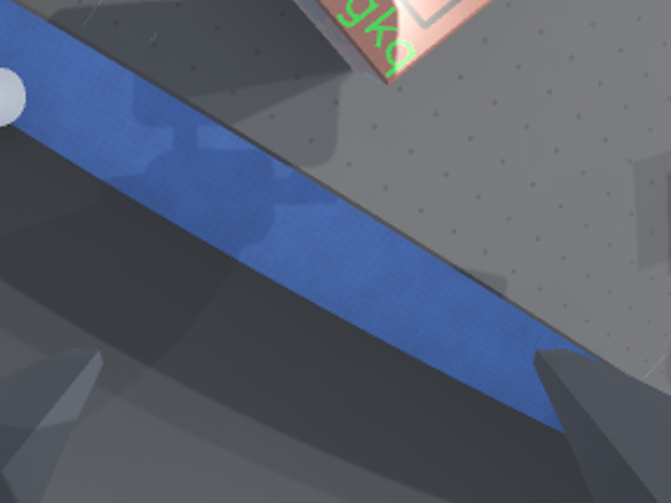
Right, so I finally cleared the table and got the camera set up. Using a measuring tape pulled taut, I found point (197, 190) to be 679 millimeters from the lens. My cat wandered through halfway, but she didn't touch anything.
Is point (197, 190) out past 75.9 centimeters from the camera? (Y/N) N
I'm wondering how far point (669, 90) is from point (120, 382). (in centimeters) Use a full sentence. A string stretched from point (120, 382) to point (669, 90) would measure 38.3 centimeters.
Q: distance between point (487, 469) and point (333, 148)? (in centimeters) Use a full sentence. A string stretched from point (487, 469) to point (333, 148) would measure 57.6 centimeters.
